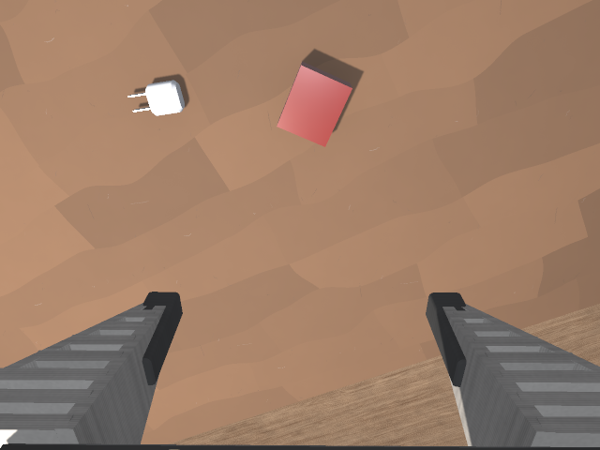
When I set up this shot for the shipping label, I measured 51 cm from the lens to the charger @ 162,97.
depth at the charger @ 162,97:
51 cm
